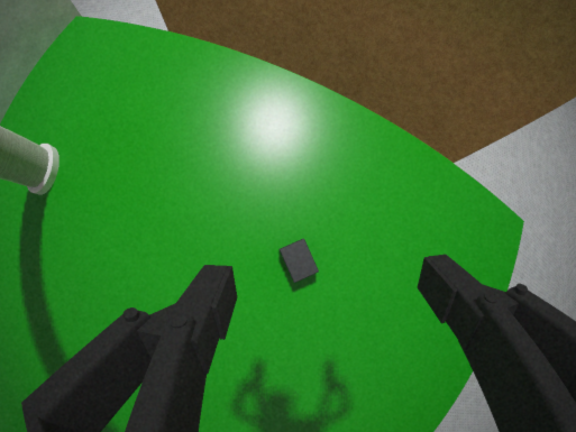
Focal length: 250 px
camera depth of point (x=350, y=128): 32.8 centimeters
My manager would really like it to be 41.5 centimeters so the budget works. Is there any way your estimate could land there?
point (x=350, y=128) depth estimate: 32.8 centimeters
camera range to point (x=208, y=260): 29.8 centimeters
